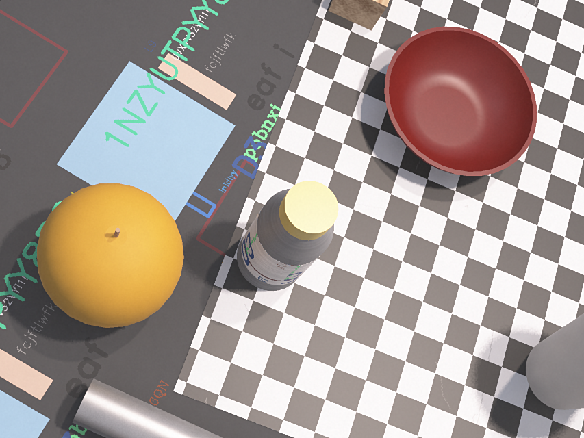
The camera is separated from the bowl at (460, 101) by 0.703m.
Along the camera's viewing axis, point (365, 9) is 0.689m out.
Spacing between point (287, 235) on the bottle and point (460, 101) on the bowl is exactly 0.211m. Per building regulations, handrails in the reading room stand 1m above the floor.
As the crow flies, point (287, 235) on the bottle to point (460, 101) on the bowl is 0.211m.
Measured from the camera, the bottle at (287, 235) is 0.556m away.
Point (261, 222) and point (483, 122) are 0.213m apart.
